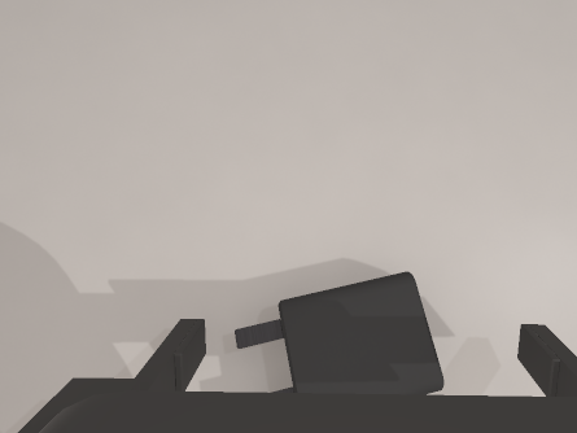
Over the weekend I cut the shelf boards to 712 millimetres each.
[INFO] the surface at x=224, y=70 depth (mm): 190
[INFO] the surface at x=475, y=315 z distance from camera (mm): 155
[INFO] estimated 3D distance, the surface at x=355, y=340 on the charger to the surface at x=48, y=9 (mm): 195
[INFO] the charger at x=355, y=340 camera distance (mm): 141
